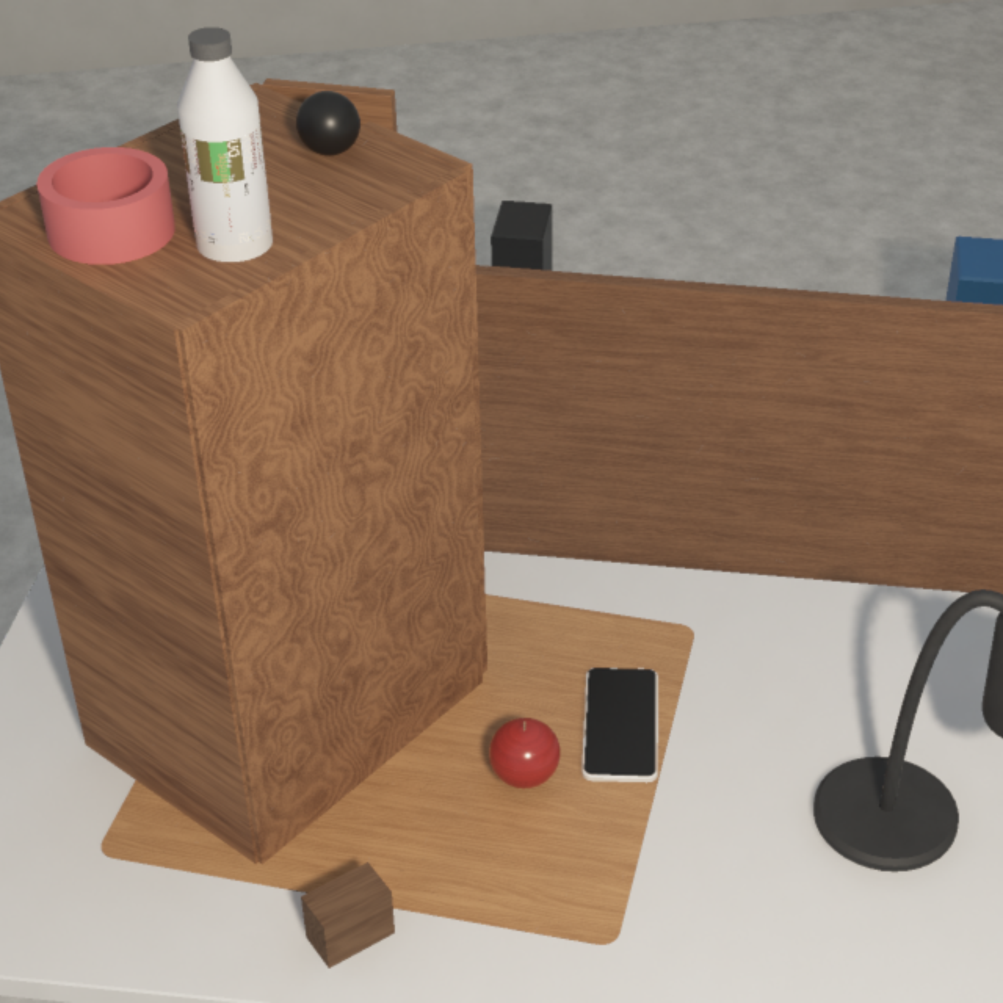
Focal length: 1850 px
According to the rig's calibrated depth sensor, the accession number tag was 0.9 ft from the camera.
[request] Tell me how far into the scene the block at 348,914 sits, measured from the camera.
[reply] Roughly 5.3 ft.
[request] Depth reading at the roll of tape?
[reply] The roll of tape sits about 4.6 ft away.
